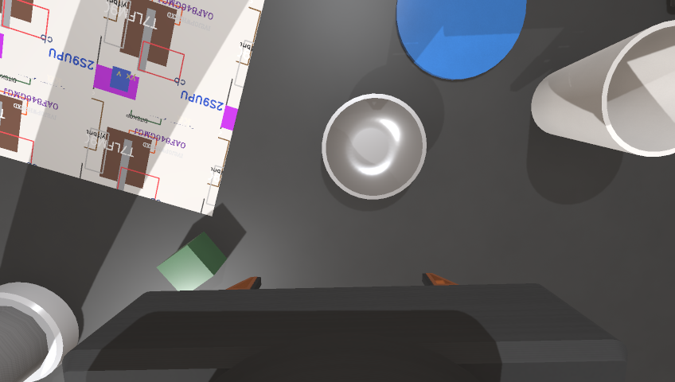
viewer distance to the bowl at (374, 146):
24.8cm
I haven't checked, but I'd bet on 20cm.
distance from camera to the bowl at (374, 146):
24.8cm
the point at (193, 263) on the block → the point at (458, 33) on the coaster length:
27.3cm
